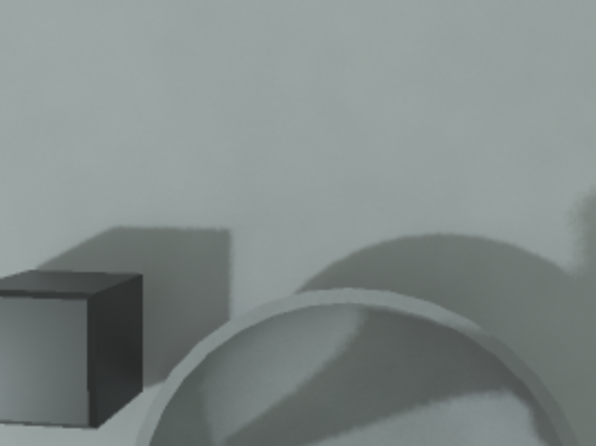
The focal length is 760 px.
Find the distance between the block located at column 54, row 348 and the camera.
0.16 meters.
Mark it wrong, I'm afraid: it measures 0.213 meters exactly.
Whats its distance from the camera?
0.213 meters.
